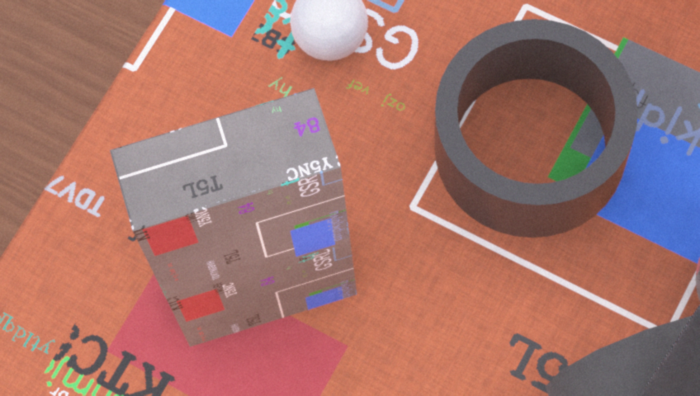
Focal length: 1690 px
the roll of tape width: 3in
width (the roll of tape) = 3in
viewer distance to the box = 22in
